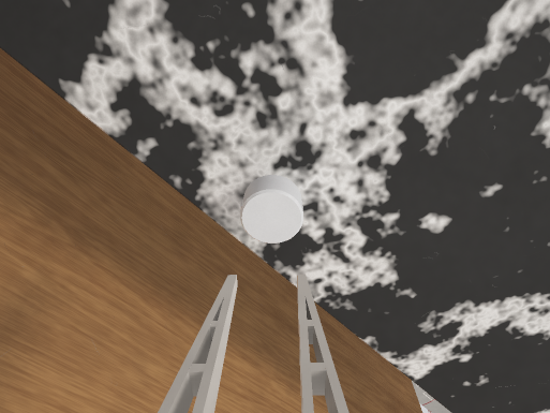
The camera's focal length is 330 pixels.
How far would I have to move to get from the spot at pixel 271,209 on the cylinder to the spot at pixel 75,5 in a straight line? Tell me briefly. Just about 12.6 centimetres.
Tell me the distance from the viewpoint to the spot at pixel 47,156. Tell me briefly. It's 44.1 centimetres away.
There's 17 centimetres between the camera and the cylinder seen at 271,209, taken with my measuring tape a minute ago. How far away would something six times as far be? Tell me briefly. It works out to 102 centimetres.
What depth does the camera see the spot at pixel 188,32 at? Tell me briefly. The camera is 14.9 centimetres from the spot at pixel 188,32.
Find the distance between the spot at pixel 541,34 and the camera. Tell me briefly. That's 14.3 centimetres.
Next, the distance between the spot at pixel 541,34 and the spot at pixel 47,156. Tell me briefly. Straight line: 51.5 centimetres.
